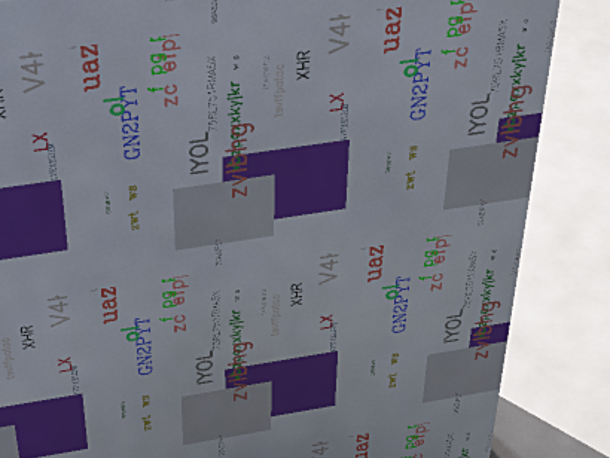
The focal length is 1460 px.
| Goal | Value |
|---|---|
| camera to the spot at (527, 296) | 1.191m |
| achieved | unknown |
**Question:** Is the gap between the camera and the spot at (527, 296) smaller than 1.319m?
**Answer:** No

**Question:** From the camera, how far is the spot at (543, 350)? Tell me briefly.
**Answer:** It's 1.68m away.

